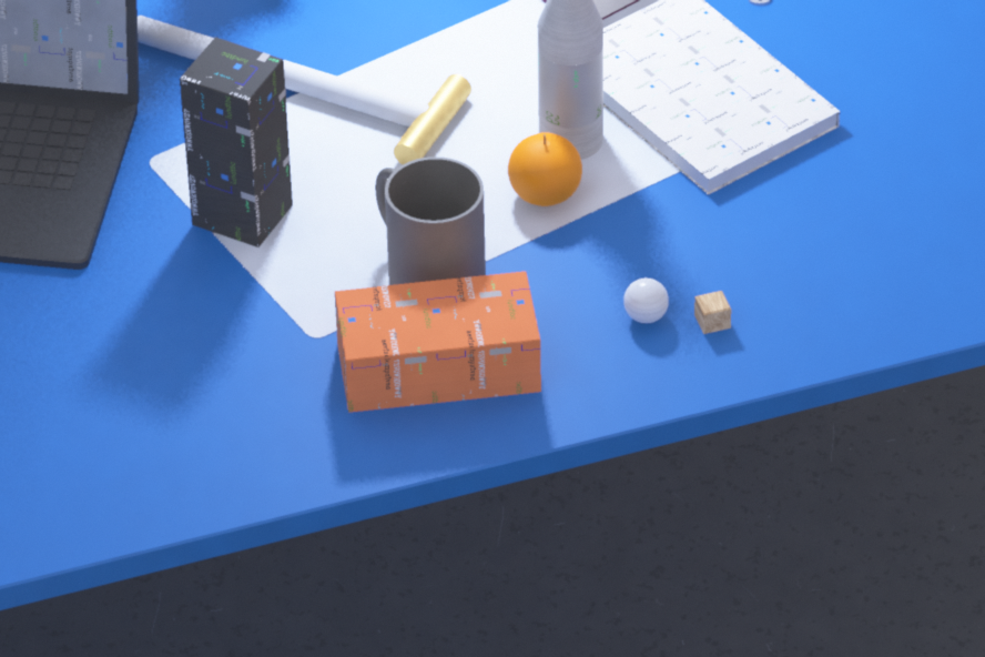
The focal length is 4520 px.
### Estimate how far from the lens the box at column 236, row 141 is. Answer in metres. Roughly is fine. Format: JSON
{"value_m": 4}

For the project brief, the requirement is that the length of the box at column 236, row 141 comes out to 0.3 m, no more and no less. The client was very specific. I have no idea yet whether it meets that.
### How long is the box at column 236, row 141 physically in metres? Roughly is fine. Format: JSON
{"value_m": 0.2}

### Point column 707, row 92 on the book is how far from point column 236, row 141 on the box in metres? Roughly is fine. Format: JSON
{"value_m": 0.5}

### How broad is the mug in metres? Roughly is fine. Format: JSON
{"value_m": 0.1}

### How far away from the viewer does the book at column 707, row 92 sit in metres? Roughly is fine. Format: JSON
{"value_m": 4.2}

